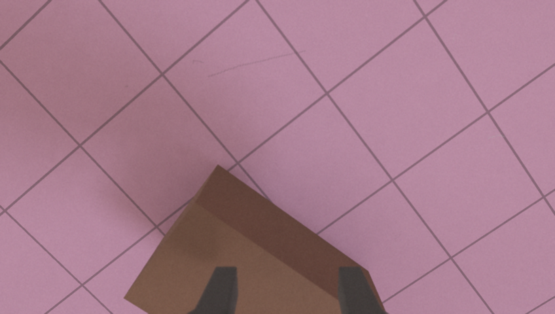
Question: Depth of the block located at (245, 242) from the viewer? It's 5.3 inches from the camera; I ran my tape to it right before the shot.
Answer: 5.3 inches

